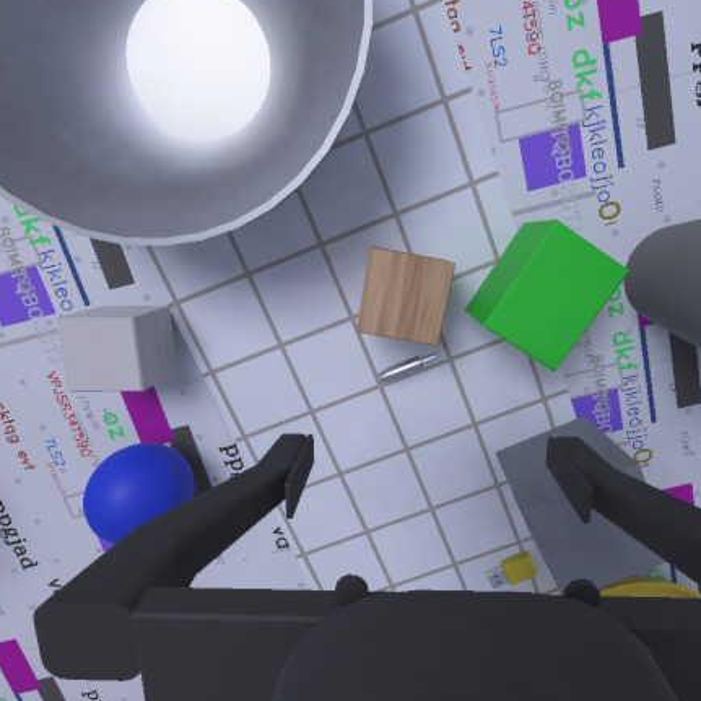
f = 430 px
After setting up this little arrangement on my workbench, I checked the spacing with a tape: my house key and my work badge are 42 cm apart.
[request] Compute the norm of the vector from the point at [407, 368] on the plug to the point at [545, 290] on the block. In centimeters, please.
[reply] 9.2
